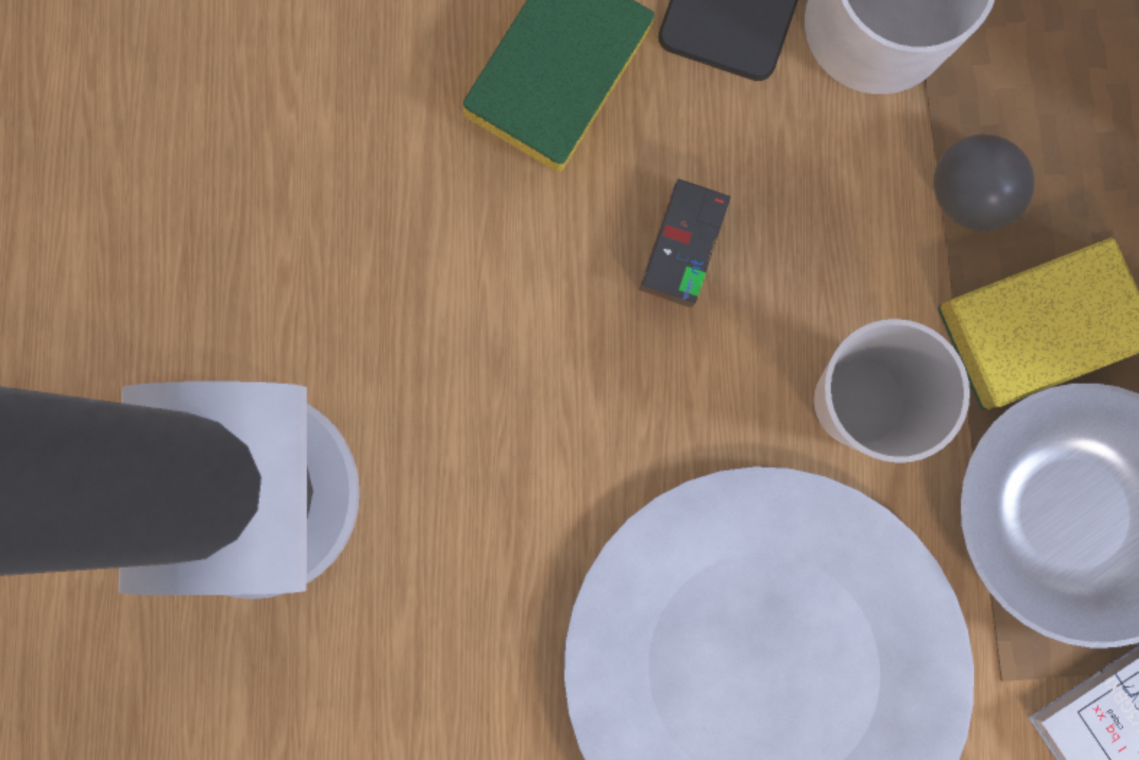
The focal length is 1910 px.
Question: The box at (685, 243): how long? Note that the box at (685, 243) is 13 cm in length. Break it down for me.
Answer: Real span ≈ 13.0 cm (your figure)
So the length is 13.0 cm.
